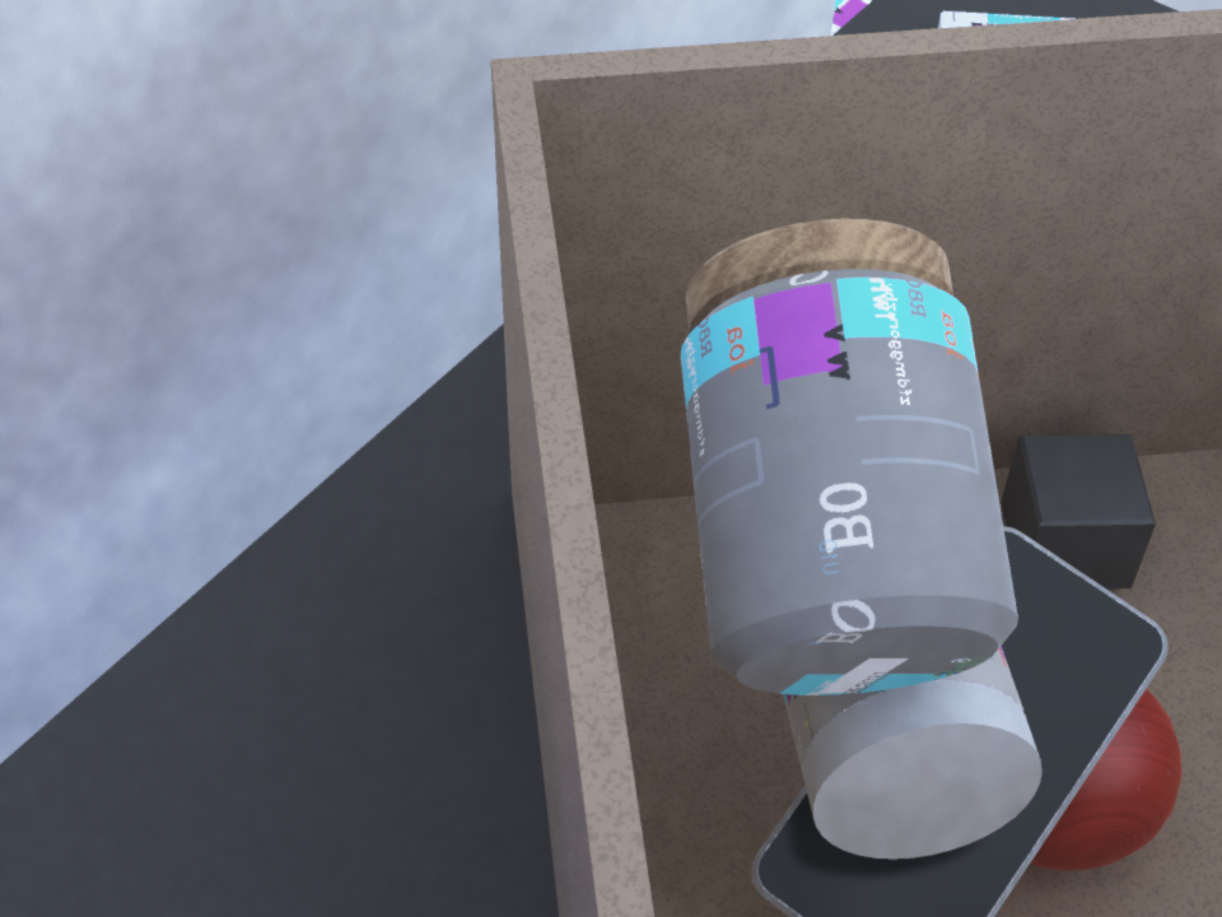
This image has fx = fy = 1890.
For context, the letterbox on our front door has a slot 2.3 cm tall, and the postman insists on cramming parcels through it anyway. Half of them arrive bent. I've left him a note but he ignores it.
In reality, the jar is 7.7 cm wide.
